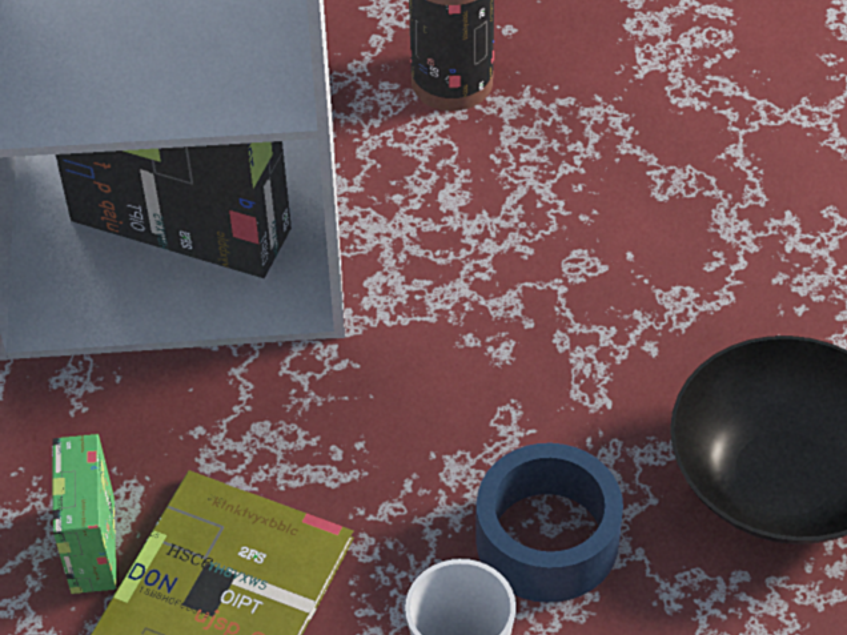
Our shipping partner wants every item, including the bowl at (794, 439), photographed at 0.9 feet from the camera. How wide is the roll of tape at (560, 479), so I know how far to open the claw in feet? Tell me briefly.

0.3 feet or so.

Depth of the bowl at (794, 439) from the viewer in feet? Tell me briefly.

About 5.2 feet.

